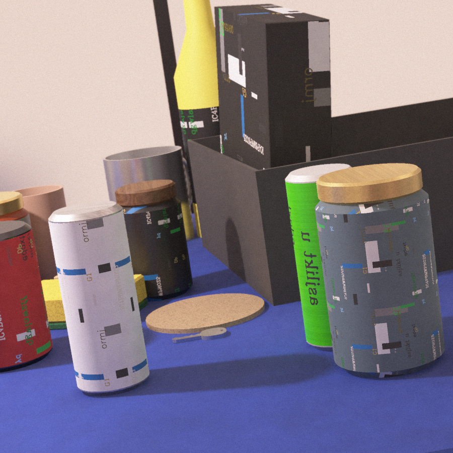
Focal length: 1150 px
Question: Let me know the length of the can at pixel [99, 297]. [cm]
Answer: 13.9 cm

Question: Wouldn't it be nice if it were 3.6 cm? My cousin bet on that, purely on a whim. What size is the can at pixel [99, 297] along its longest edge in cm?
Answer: 13.9 cm

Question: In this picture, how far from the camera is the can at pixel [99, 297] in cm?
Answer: 80.6 cm

